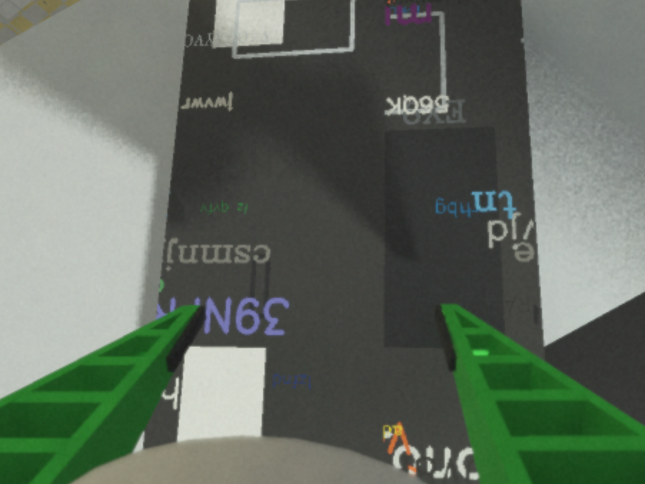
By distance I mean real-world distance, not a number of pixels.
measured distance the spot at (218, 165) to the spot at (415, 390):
10 centimeters
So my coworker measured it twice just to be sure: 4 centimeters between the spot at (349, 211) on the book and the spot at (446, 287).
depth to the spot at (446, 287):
14.8 centimeters
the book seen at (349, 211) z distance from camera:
15.9 centimeters
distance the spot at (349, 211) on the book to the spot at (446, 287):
4 centimeters
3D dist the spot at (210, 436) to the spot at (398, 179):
10 centimeters
